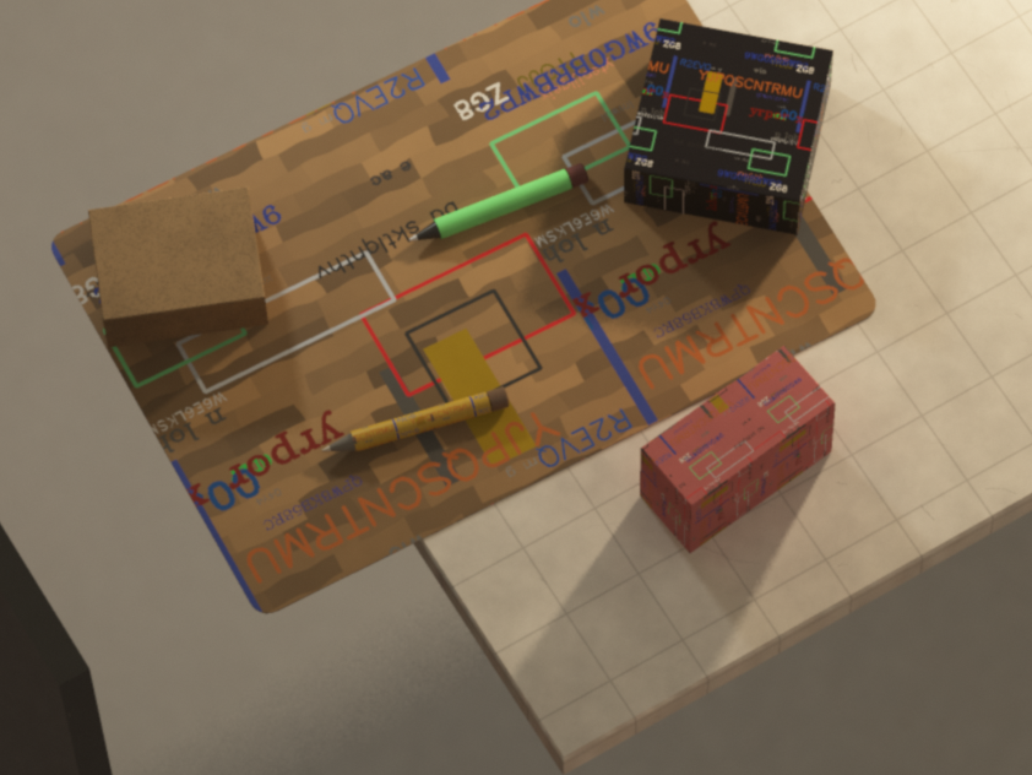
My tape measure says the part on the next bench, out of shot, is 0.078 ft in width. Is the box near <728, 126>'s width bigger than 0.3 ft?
Yes.

